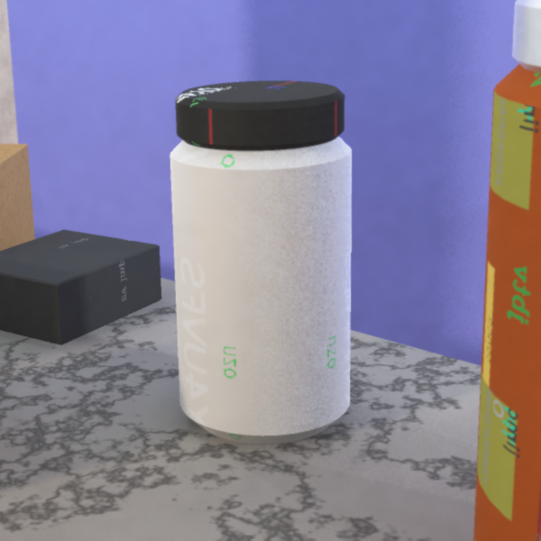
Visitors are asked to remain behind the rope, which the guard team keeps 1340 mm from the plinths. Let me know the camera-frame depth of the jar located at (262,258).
About 346 mm
